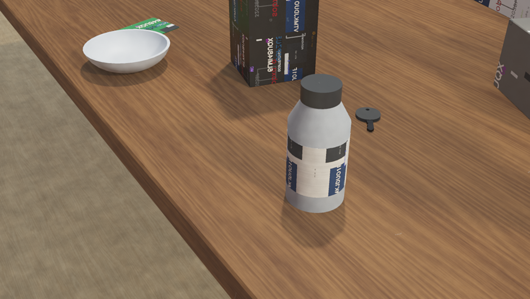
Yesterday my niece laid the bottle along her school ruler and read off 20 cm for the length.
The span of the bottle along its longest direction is 20 cm.
